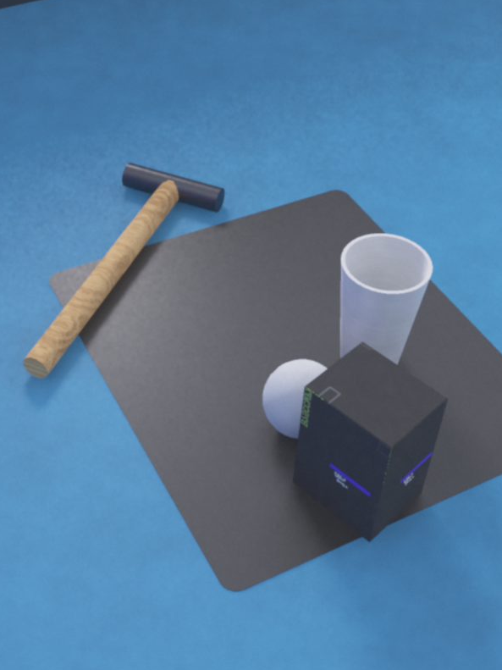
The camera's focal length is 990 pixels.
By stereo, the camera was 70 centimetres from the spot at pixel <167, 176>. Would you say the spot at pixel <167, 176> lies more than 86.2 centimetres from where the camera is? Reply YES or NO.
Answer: NO
